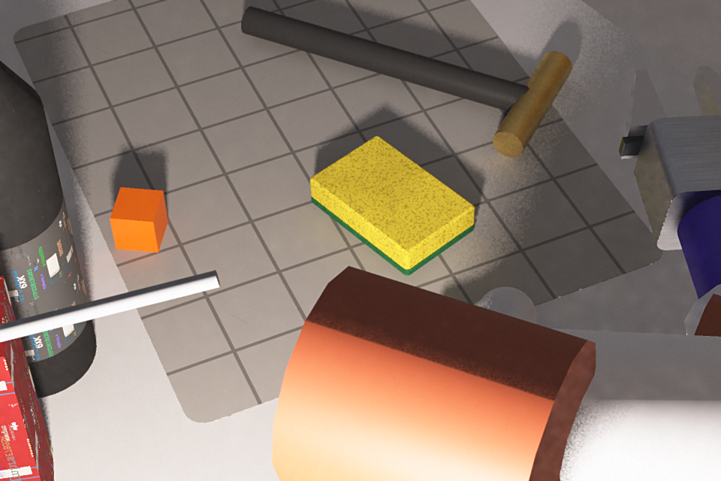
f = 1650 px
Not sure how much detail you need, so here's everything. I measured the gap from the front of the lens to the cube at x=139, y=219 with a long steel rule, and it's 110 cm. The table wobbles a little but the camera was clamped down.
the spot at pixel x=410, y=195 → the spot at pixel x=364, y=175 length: 4 cm
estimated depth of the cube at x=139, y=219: 110 cm
